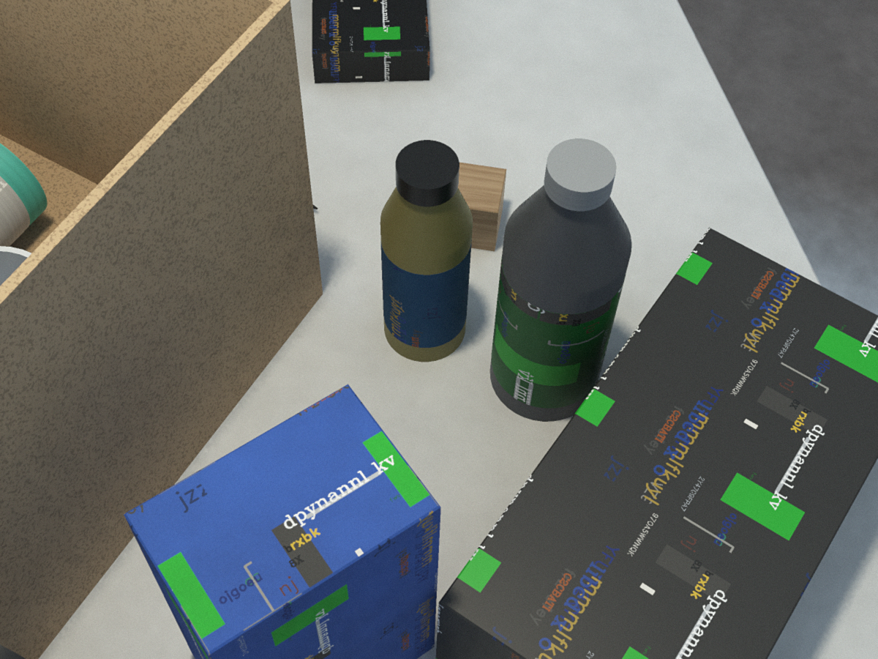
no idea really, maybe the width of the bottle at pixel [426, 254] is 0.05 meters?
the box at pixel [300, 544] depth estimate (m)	0.44
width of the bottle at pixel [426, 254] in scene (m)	0.04
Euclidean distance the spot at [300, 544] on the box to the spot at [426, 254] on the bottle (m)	0.19
